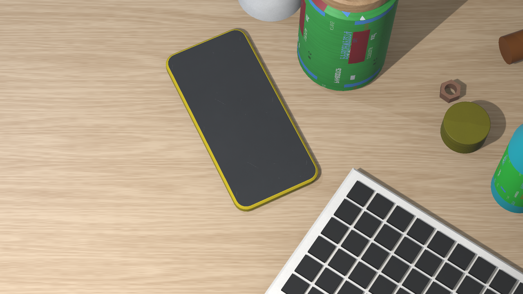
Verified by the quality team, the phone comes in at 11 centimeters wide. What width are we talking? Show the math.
Real span ~ 11.0 cm (given)
There's nothing to calculate: the width is 11.0 cm.
